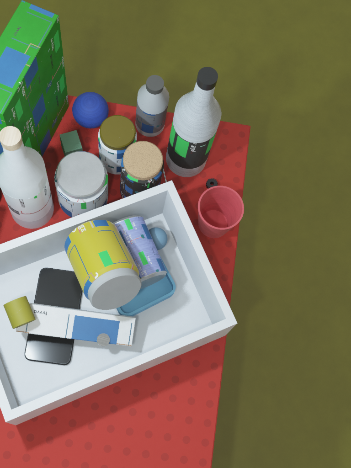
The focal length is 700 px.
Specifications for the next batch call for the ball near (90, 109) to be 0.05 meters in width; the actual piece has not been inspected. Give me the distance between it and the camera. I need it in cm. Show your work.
True size ≈ 6.5 cm
Endpoints: (72, 110), (108, 110)
Size in the image = 108 - 72 = 36 px
Depth = focal length × true size / size in the image = 700 × 6.5 / 36 = 126.4 cm
